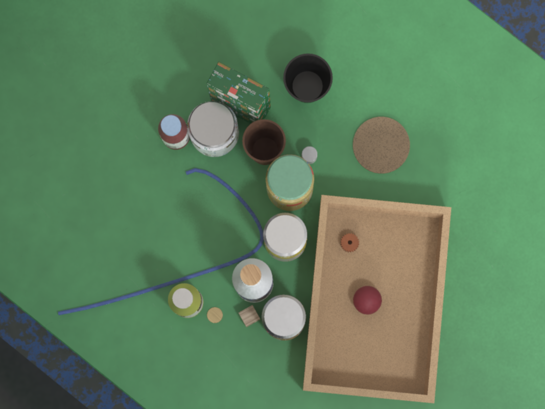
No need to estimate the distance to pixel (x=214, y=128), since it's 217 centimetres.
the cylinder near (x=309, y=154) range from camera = 222 centimetres
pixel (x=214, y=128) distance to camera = 217 centimetres
